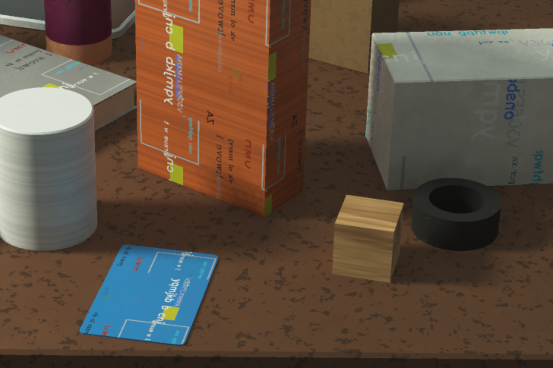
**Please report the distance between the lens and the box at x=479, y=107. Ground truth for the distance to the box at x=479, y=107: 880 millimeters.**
880 millimeters.

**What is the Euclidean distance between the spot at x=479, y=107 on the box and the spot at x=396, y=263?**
114 millimeters.

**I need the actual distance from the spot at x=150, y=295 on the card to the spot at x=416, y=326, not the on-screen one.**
139 millimeters.

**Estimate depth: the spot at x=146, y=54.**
873 millimeters.

